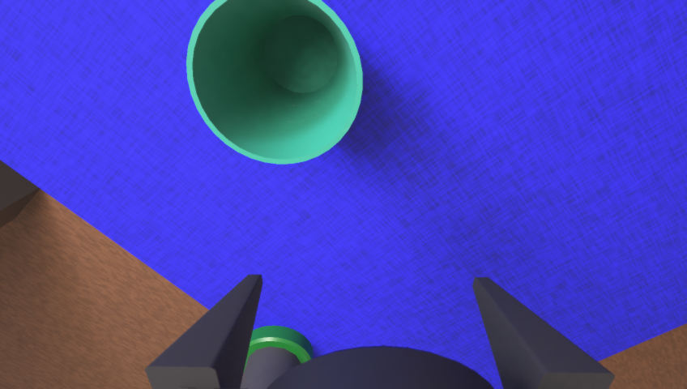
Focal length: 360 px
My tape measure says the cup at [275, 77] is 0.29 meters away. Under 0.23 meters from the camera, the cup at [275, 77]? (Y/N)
N
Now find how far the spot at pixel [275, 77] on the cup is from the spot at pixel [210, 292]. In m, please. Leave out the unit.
0.253
